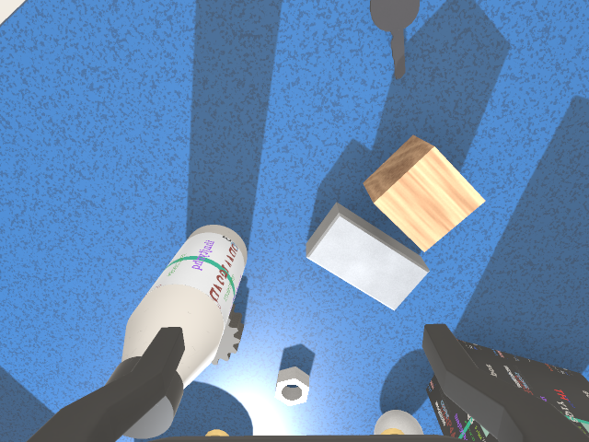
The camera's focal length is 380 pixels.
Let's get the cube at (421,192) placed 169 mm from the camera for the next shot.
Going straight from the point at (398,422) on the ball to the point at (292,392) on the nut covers 87 mm.
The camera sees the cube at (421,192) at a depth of 213 mm.
